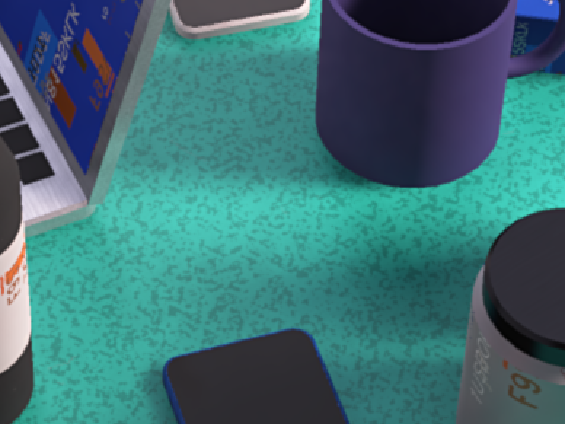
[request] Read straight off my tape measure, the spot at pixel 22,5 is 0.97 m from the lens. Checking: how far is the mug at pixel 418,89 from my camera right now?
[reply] 0.922 m.
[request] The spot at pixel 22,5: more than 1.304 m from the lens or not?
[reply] No.
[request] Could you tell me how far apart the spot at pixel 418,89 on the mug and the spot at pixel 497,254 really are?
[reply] 0.109 m.
